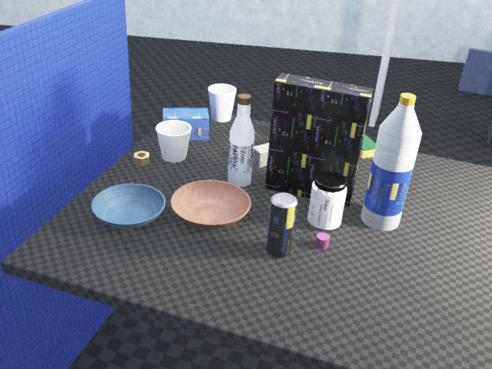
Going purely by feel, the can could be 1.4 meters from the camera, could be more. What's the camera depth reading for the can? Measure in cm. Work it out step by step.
True size ≈ 14.0 cm
Endpoints: (278, 258), (285, 193)
Size in the image = sqrt((285 - 278)^2 + (258 - 193)^2) = 65 px
Focal length ≈ 550 px
Depth = focal length * true size / size in the image = 550 * 14.0 / 65 = 118.5 cm
